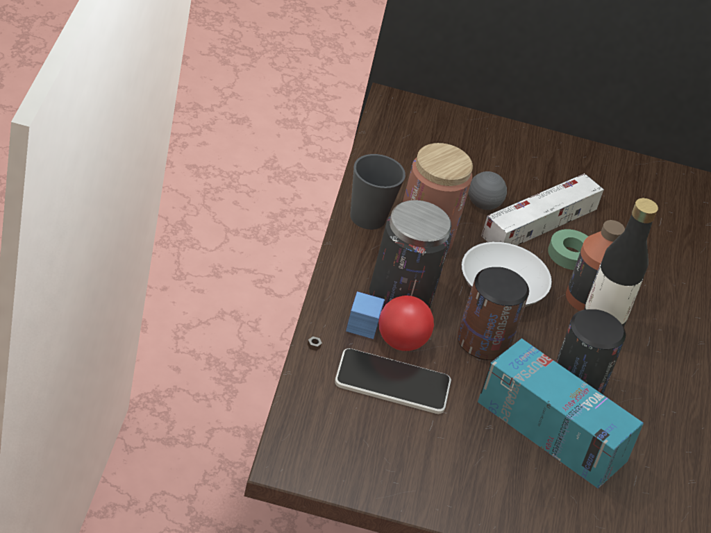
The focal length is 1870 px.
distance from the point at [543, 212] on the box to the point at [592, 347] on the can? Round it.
0.3 m
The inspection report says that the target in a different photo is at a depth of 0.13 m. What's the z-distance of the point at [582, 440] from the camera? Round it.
2.4 m
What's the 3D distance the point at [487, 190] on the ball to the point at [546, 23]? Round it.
0.3 m
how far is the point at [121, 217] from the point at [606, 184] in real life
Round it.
0.7 m
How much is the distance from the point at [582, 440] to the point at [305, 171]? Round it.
1.9 m
